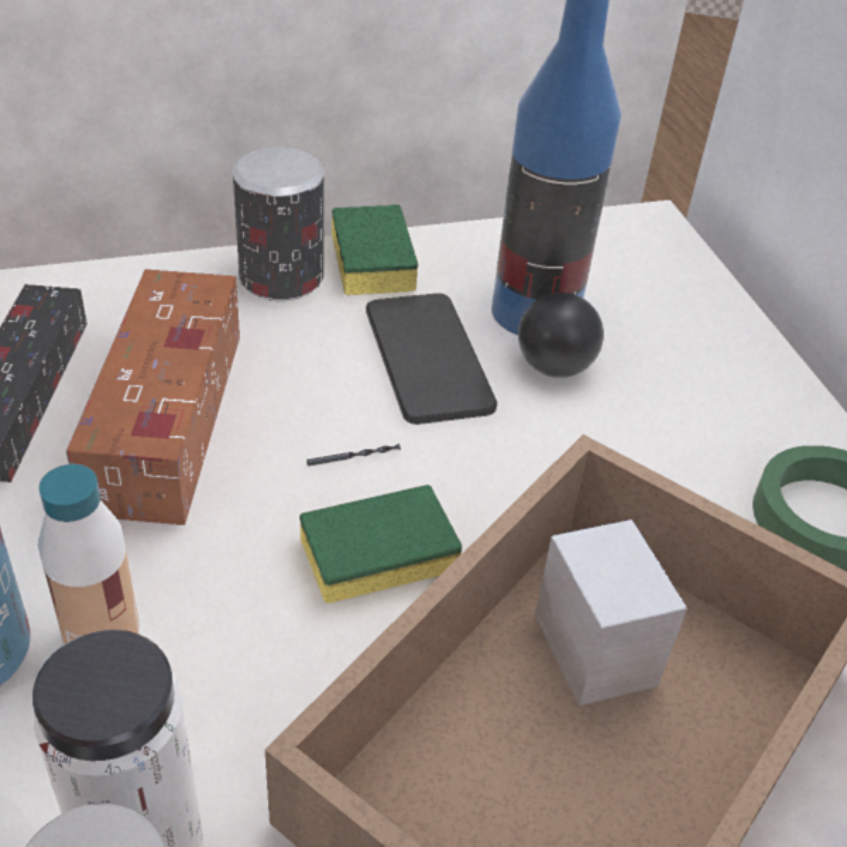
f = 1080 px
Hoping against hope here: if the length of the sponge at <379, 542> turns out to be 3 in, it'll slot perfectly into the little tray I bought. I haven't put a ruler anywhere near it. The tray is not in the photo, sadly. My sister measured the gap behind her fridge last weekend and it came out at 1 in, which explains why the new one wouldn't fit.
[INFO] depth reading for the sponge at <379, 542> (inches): 27
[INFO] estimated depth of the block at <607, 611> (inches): 23
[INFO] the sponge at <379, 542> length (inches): 4
